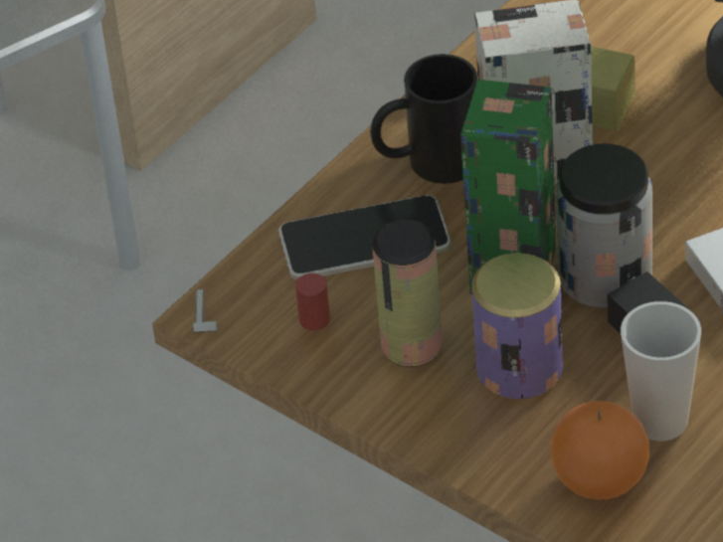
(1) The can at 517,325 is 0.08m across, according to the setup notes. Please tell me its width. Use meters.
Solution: 0.08m
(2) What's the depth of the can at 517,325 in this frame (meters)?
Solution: 2.77m
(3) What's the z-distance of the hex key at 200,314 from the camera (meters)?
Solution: 2.93m
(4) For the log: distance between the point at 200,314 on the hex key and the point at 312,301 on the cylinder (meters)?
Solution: 0.12m
